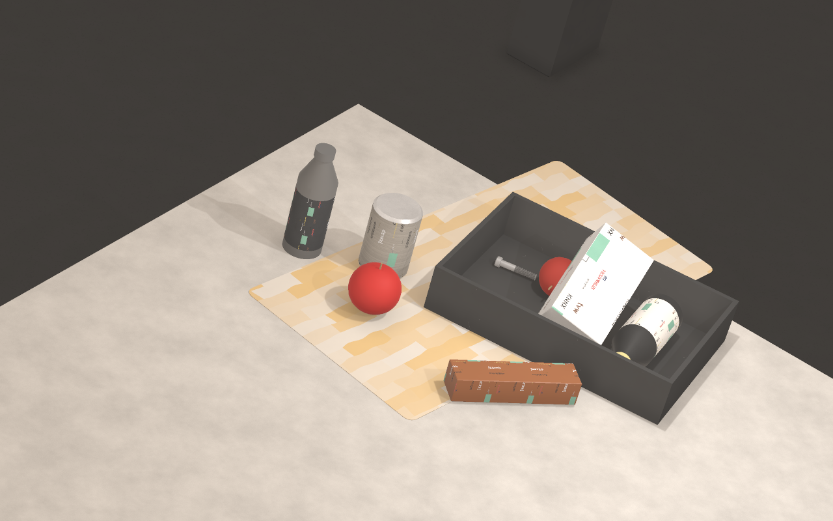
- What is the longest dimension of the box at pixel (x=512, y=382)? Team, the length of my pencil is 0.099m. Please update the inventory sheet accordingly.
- 0.19m
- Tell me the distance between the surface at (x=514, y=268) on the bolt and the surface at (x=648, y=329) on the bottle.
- 0.25m
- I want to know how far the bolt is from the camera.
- 3.83m
